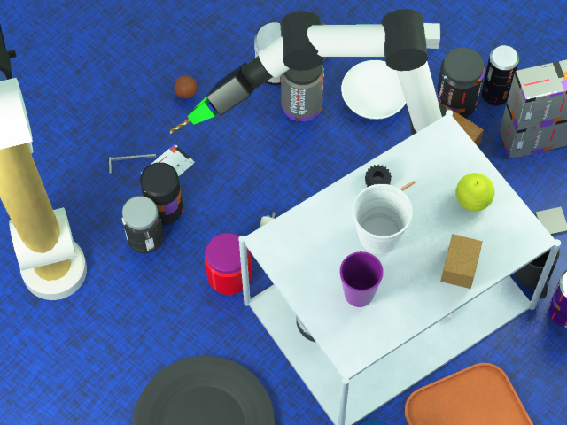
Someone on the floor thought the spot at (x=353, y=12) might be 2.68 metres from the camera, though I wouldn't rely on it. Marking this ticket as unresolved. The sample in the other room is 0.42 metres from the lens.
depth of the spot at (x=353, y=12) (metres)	2.76
